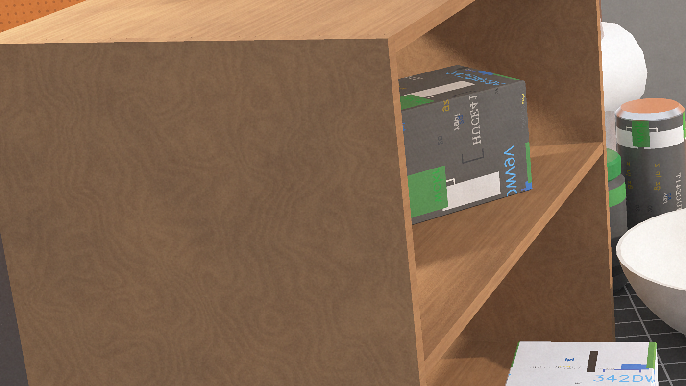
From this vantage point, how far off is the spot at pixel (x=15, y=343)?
307.3 centimeters.
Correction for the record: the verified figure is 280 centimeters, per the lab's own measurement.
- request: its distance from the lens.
280 centimeters.
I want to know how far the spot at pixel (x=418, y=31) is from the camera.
58.6 centimeters.
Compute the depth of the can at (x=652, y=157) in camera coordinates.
102 centimeters.
